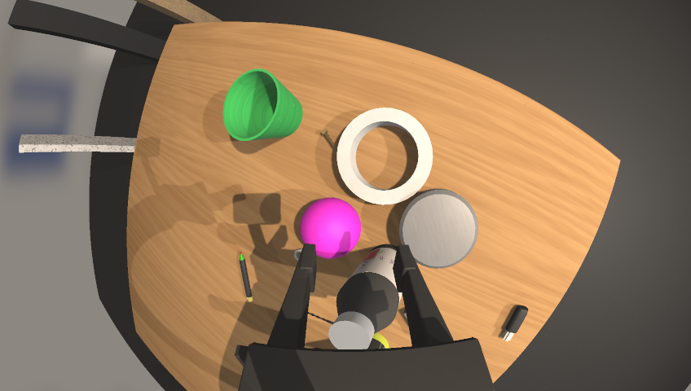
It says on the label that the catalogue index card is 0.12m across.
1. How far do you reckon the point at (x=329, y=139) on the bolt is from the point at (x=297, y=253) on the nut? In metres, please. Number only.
0.159
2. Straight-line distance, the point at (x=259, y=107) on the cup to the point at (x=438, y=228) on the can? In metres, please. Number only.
0.274
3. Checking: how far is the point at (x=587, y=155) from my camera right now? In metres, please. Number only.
0.202
